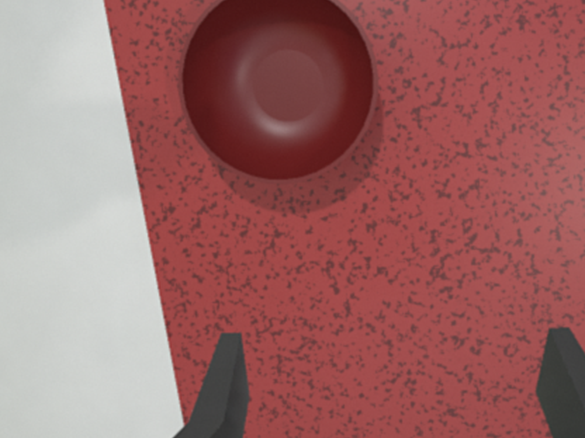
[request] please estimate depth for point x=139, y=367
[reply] I'd estimate 0.496 m.
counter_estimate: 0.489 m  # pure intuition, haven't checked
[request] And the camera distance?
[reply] Roughly 0.496 m.
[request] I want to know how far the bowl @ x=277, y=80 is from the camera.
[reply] It's roughly 0.43 m from the lens.
